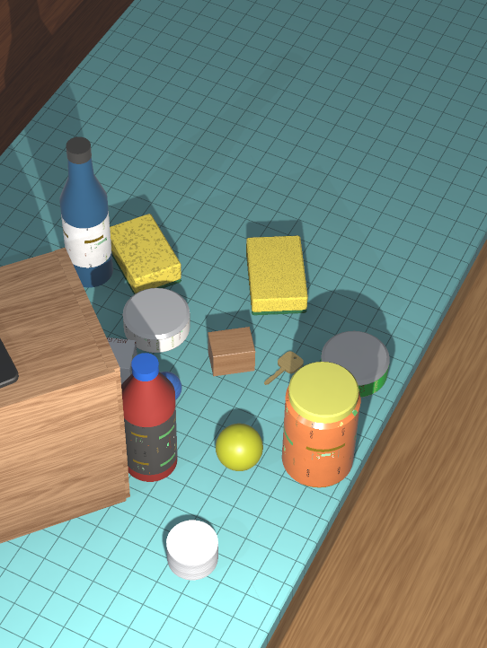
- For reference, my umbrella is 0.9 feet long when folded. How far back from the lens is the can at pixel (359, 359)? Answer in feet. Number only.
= 6.1
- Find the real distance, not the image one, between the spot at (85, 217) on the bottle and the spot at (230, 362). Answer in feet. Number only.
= 0.8
